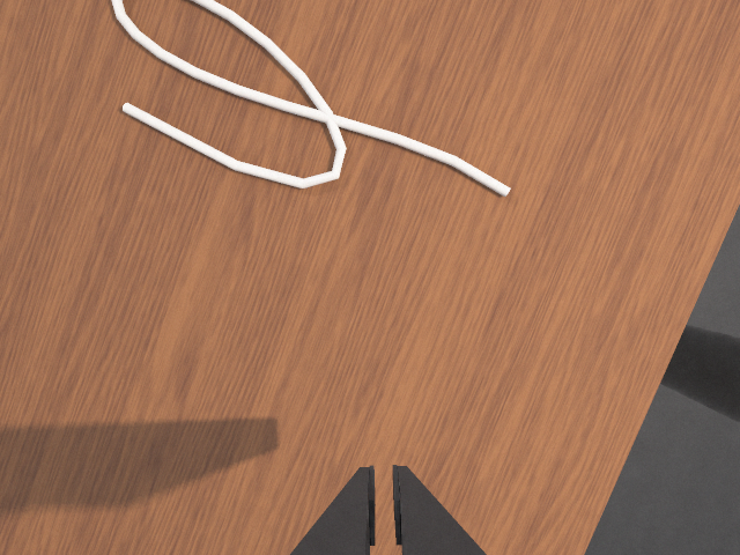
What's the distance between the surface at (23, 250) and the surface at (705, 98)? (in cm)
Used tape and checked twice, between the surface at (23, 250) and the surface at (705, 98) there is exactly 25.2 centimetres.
25.2 centimetres
